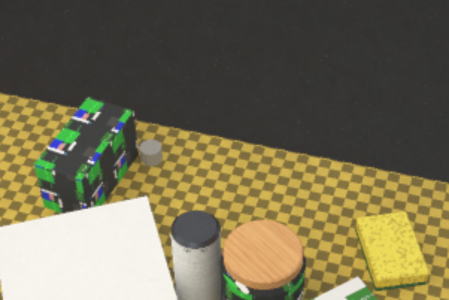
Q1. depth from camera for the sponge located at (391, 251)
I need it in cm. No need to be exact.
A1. 106 centimetres or so.

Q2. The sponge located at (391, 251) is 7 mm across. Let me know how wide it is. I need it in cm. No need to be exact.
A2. That 7 mm doesn't fit this picture. I'd estimate 7 centimetres.

